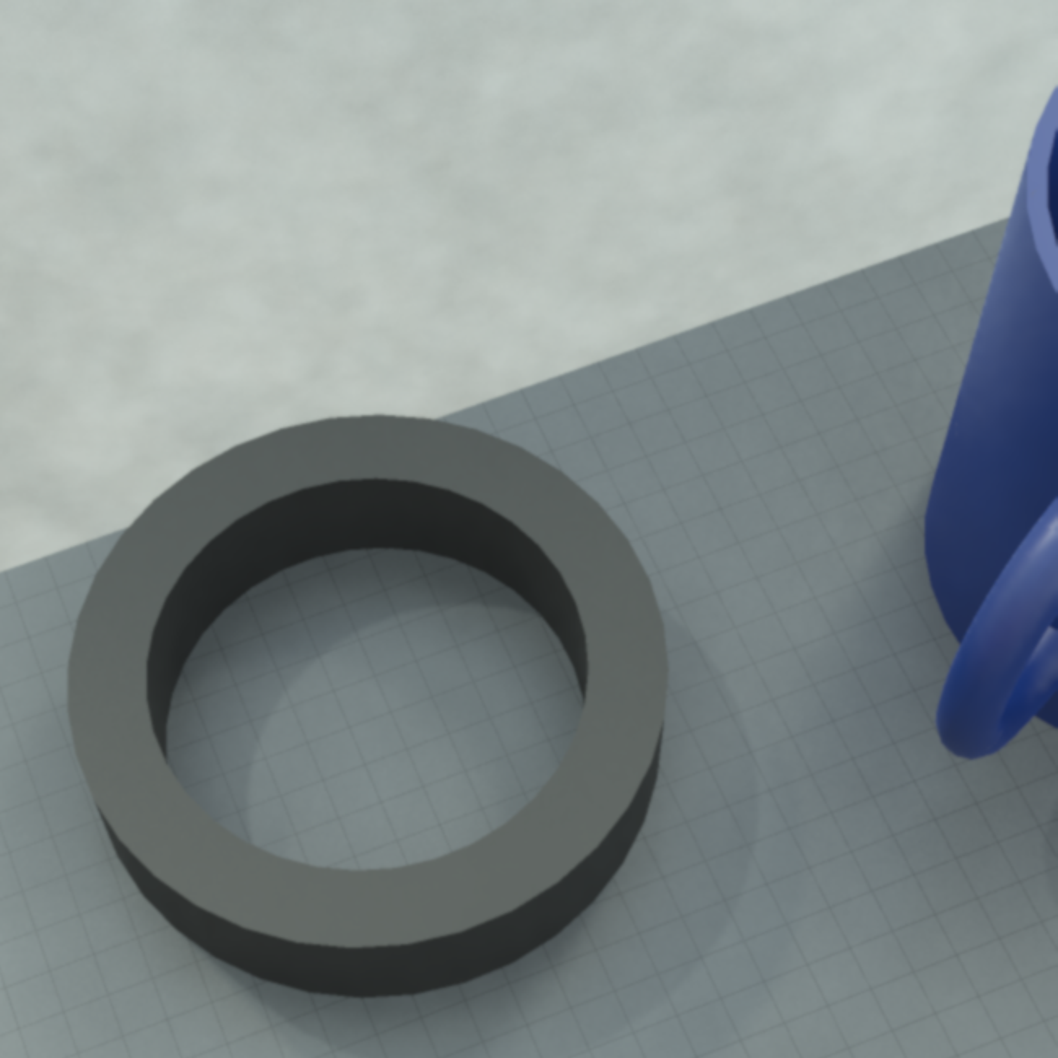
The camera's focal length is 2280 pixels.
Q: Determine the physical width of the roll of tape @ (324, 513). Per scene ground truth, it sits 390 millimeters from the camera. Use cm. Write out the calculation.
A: Depth ≈ 39.0 cm, as given
Edge pixels: (99, 814), (652, 593)
Span in the image = √((652 − 99)² + (814 − 593)²) = 596 px
Real span = depth × span in the image / focal length = 39.0 × 596 / 2280 = 10.2 cm
